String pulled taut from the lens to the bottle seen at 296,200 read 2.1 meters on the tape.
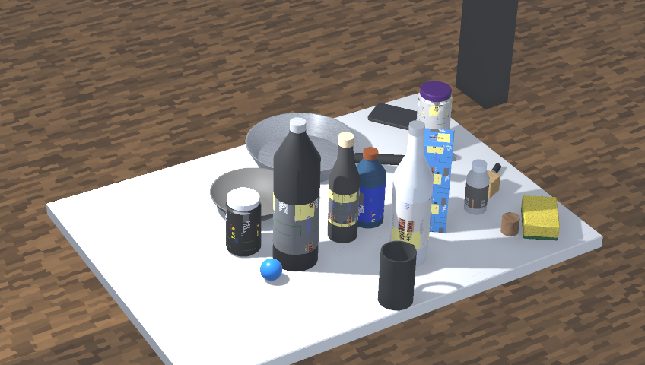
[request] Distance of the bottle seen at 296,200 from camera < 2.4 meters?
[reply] Yes
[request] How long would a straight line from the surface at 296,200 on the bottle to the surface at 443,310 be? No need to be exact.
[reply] 0.8 meters
